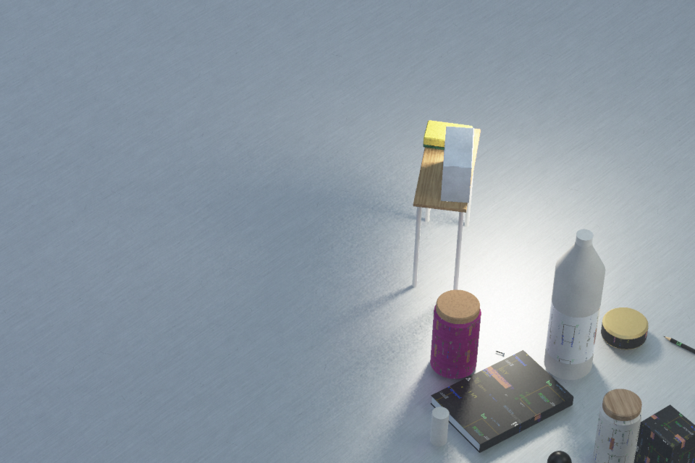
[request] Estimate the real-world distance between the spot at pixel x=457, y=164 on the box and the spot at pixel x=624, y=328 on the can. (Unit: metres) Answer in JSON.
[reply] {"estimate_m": 0.44}
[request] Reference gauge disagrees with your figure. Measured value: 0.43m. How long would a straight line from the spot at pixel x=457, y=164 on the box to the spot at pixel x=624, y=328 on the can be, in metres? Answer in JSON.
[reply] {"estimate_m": 0.43}
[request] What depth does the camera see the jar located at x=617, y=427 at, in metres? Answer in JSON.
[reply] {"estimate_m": 3.51}
